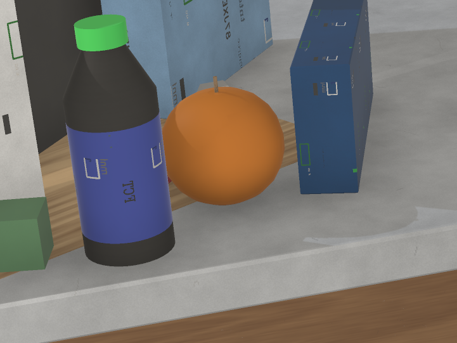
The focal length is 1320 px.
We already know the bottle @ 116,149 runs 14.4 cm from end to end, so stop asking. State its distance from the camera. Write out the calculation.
Real size = 14.4 cm (given)
Edge pixels: (98, 15), (133, 265)
Size in pixels = sqrt((133 - 98)**2 + (265 - 15)**2) = 252 px
Distance = focal length * real size / size in pixels = 1320 * 14.4 / 252 = 75.4 cm
